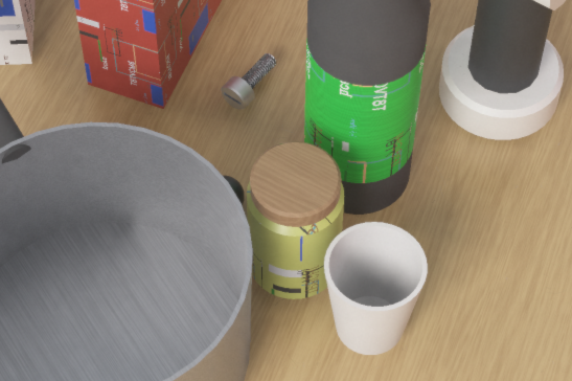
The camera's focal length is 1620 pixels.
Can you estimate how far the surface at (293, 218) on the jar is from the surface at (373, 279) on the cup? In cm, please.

9.9 cm

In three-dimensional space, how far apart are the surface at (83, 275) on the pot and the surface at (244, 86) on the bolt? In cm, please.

18.4 cm

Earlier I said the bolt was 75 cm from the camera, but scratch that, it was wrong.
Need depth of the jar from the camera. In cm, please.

101.1 cm

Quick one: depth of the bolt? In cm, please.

116.9 cm

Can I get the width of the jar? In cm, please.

6.1 cm

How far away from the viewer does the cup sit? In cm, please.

108.3 cm

